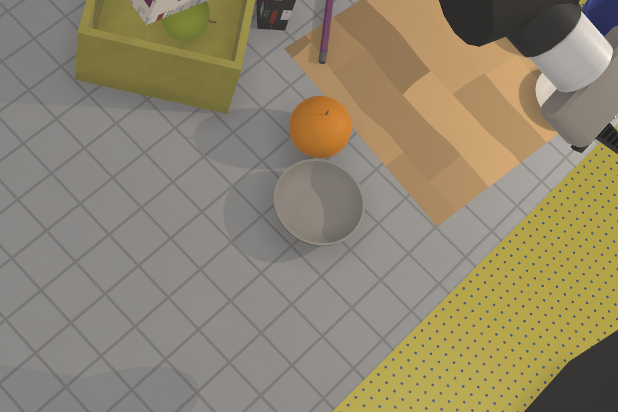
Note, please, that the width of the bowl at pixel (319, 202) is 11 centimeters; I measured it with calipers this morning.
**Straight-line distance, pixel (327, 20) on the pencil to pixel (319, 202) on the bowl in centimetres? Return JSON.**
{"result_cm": 26}

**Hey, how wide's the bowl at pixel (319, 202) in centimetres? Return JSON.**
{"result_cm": 11}

